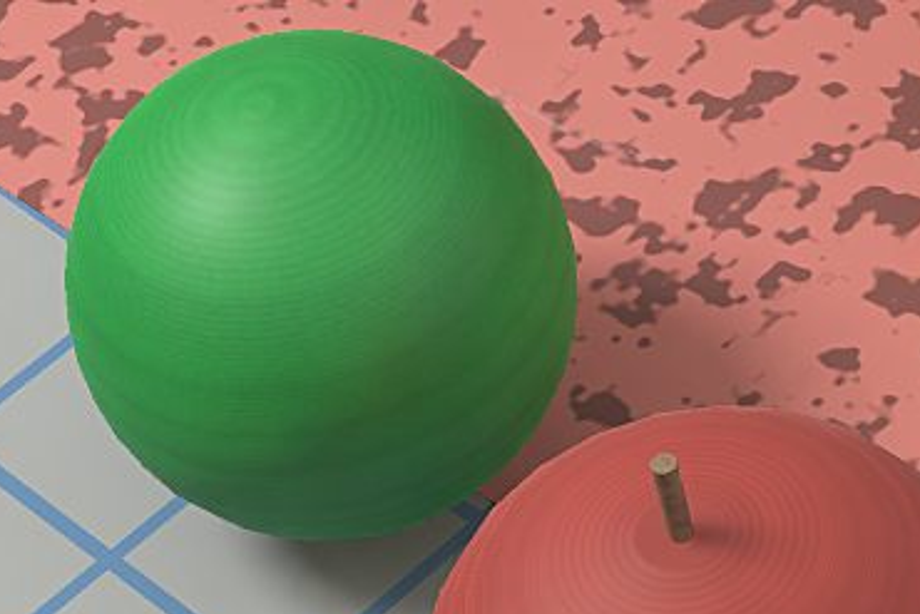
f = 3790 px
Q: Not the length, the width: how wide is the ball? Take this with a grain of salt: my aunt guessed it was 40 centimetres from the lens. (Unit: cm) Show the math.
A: Distance ≈ 41.4 cm
Edges: (65, 285), (575, 285)
Apparent size = 575 - 65 = 510 px
Physical size = distance * apparent size / focal length = 41.4 * 510 / 3790 = 5.6 cm
